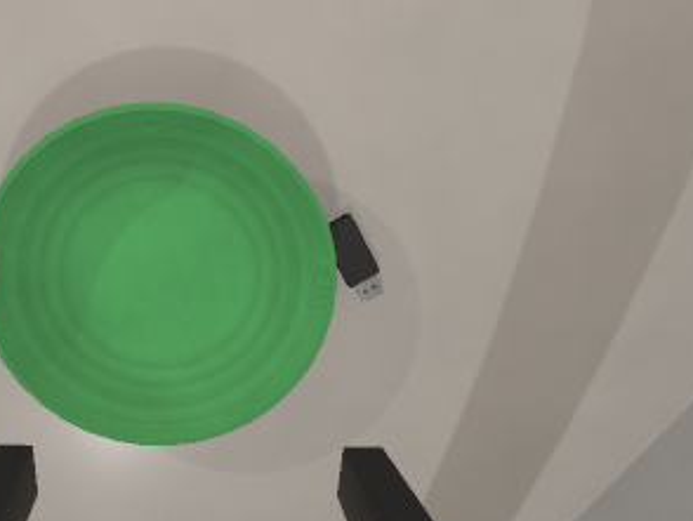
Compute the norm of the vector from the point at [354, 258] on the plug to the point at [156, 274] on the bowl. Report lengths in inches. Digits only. 4.1
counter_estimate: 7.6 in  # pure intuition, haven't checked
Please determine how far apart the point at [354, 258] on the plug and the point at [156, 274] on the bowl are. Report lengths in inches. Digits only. 4.1
